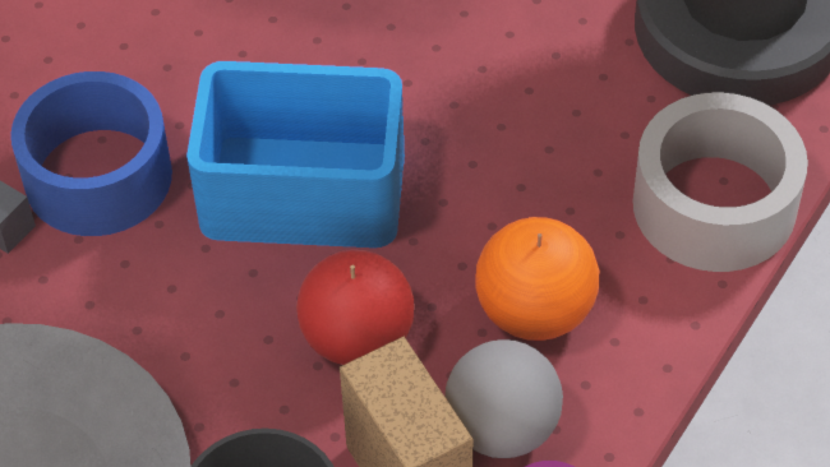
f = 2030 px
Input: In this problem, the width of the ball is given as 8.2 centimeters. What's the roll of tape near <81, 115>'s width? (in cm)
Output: 12.4
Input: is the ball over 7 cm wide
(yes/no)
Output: Yes
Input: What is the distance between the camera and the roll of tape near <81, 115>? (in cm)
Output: 177.7
